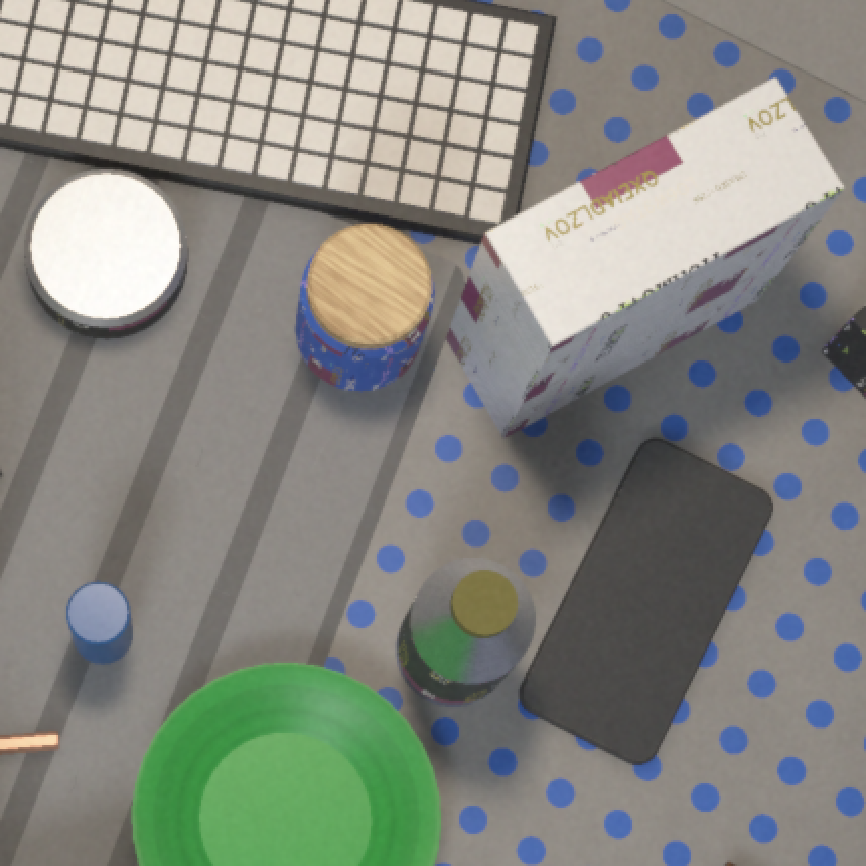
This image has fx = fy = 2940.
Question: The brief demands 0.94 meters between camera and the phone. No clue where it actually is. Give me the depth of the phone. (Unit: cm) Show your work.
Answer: Actual size: about 7.7 cm
Edges: (578, 567), (713, 635)
Size in pixels = sqrt((713 - 578)^2 + (635 - 567)^2) = 151 px
Depth = focal length * actual size / size in pixels = 2940 * 7.7 / 151 = 149.9 cm
